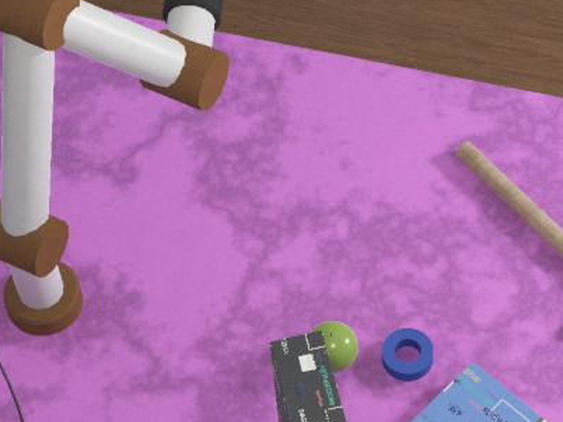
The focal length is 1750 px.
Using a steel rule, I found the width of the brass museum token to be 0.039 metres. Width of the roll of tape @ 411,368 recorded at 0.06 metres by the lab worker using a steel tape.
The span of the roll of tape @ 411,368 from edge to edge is 0.06 metres.
